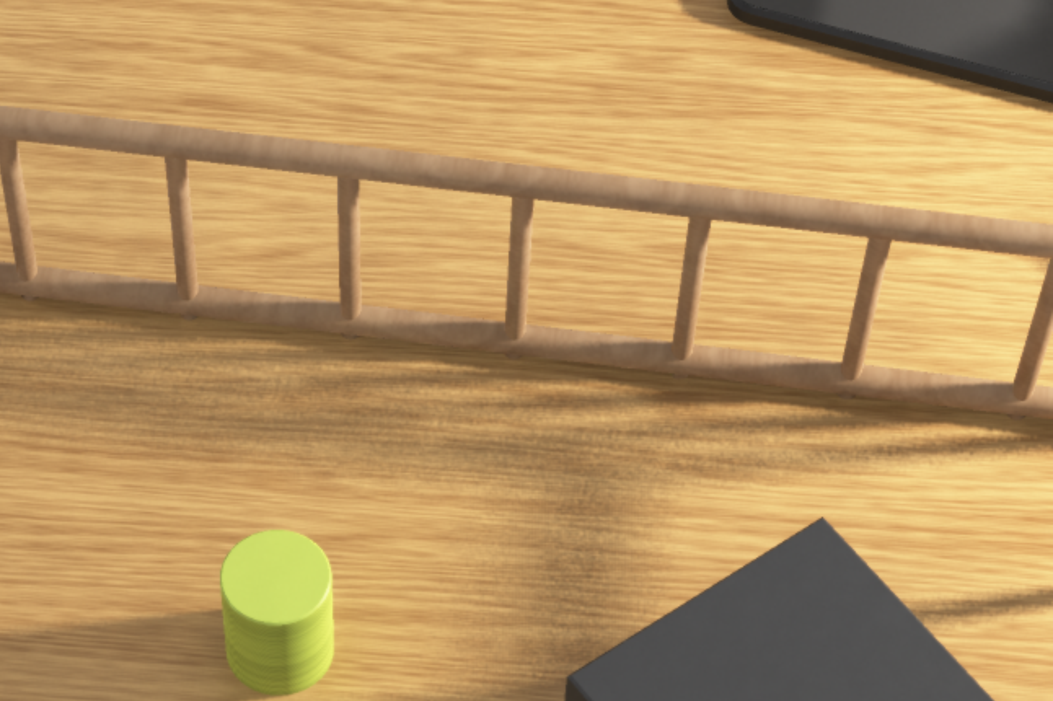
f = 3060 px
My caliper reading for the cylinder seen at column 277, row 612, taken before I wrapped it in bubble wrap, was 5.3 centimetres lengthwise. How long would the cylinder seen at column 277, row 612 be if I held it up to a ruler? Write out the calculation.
True size = 5.3 cm, as given
So the length is 5.3 cm.
